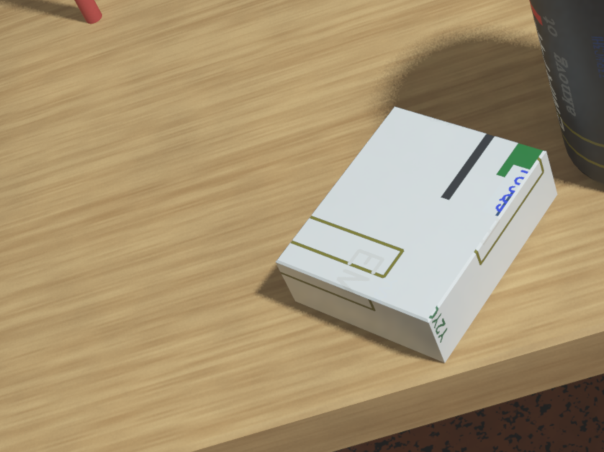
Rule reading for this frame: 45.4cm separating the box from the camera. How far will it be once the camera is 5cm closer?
40.4cm
